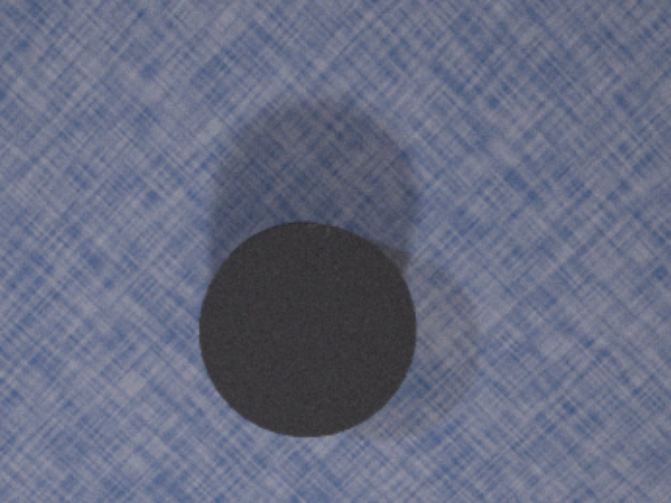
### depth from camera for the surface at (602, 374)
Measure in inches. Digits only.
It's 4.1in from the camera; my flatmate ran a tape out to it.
4.1

